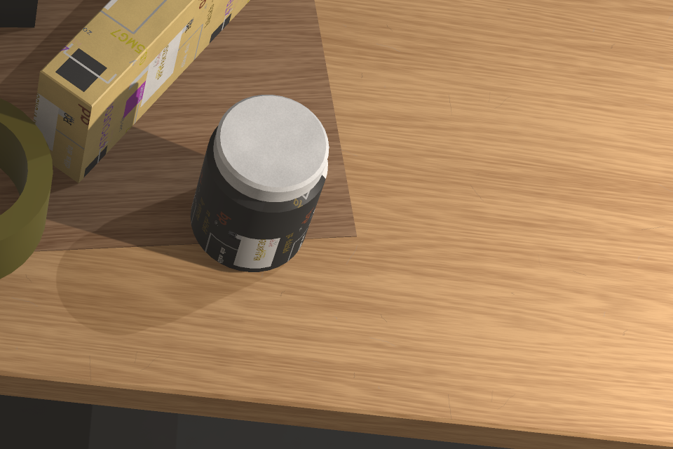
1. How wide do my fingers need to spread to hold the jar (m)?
0.07 metres
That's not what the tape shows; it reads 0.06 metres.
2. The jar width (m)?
0.06 metres
